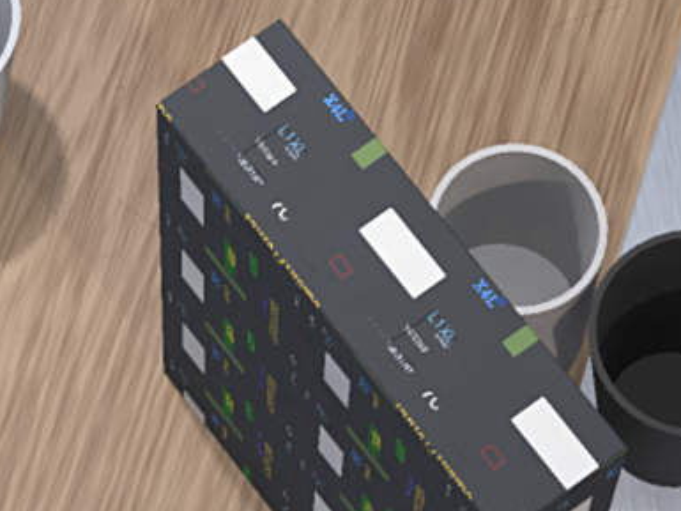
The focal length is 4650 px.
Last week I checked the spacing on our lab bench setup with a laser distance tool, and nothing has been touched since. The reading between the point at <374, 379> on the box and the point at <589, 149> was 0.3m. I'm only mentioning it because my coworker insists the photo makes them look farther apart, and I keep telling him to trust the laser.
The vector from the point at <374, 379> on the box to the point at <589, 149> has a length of 0.3m.
